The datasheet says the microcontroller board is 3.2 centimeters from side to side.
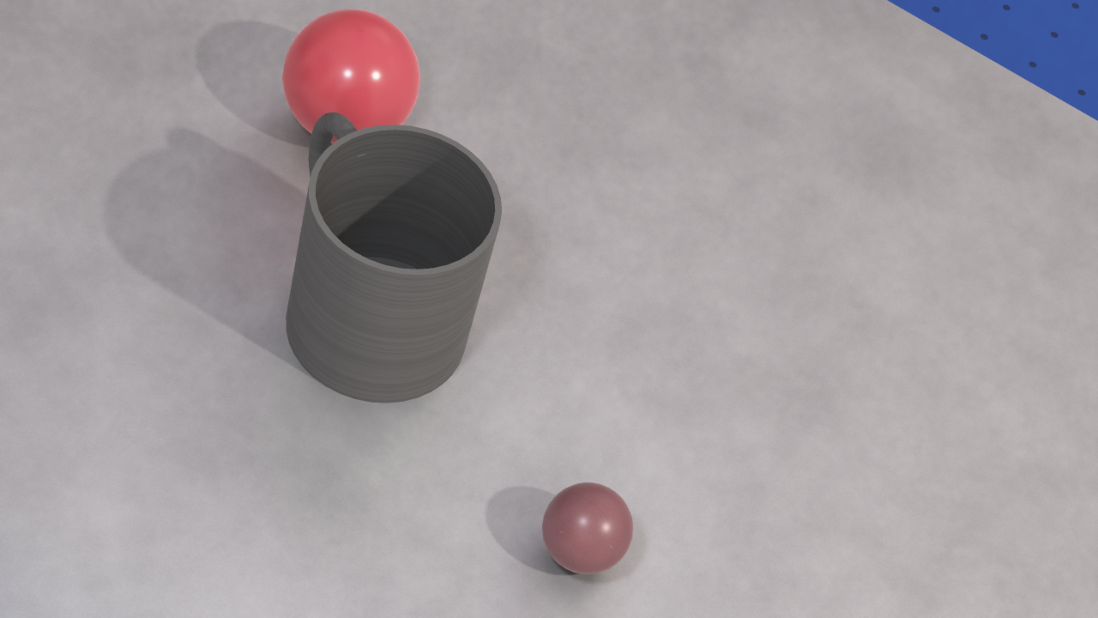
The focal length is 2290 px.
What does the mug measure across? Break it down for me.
Depth ≈ 100.0 cm
Opposite edges: (298, 247), (482, 281)
Apparent size = √((482 - 298)² + (281 - 247)²) = 187 px
Physical size = depth × apparent size / focal length = 100.0 × 187 / 2290 = 8.2 cm
